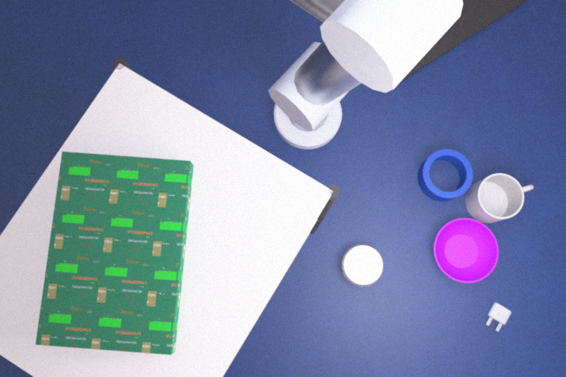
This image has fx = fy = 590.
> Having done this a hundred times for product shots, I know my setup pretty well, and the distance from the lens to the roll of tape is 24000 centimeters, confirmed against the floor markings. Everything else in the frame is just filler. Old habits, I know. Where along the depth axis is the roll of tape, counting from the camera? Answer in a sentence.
That 24000 centimeters doesn't fit this picture. I'd estimate 122.4 centimeters.
